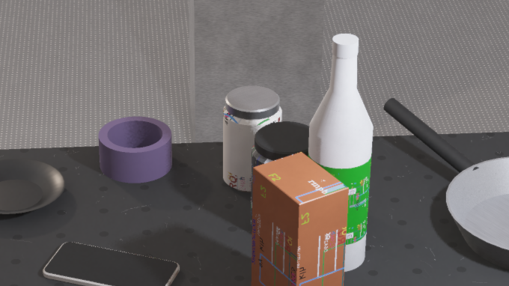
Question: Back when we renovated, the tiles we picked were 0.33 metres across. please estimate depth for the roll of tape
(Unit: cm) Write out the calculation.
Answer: True size ≈ 9.8 cm
Edges: (99, 151), (171, 147)
Size in pixels = √((171 − 99)² + (151 − 147)²) = 72 px
Focal length ≈ 1500 px
Depth = focal length × true size / size in pixels = 1500 × 9.8 / 72 = 204.2 cm
